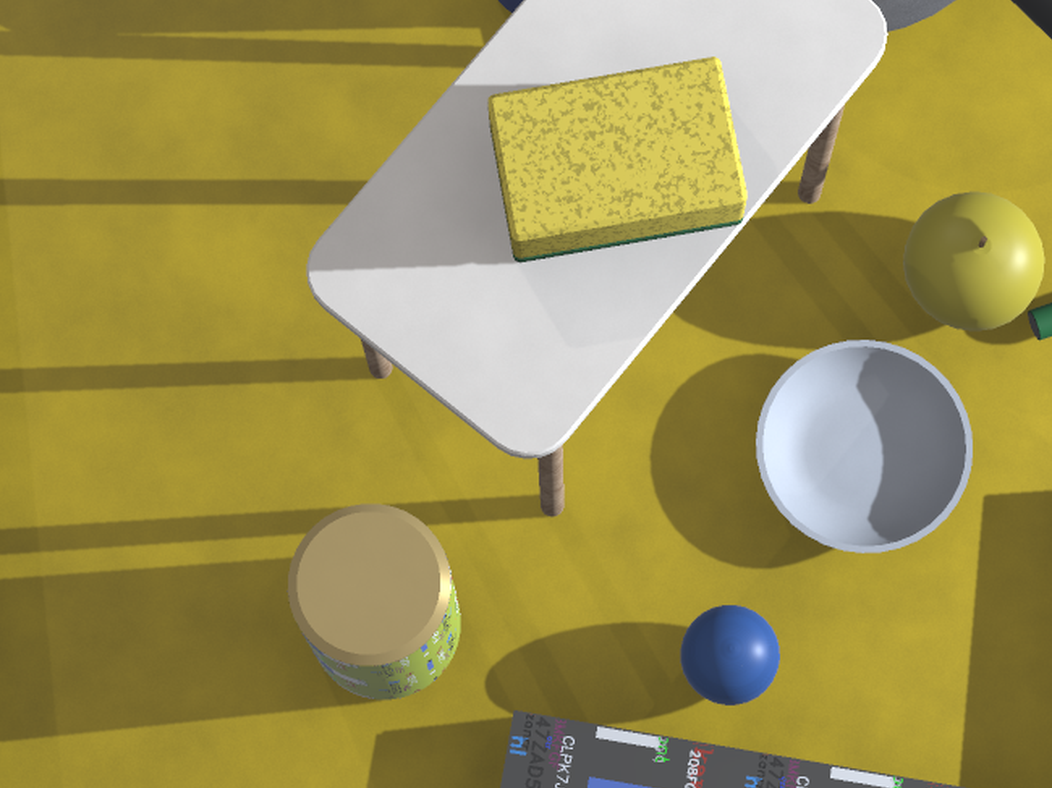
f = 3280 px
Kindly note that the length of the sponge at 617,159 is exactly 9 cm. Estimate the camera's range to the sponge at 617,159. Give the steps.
Actual span ≈ 9.0 cm (as stated)
Edges: (500, 179), (735, 139)
Span in pixels = √((735 - 500)² + (179 - 139)²) = 238 px
Distance = focal length · actual span / span in pixels = 3280 · 9.0 / 238 = 124.0 cm
